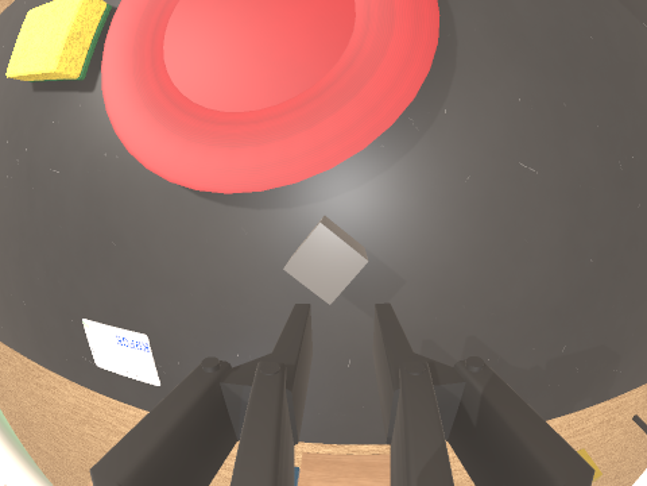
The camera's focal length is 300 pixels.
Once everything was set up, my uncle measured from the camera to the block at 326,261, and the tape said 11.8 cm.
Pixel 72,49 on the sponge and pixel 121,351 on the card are 20.4 cm apart.
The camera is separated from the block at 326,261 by 11.8 cm.
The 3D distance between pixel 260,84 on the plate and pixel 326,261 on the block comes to 8.8 cm.
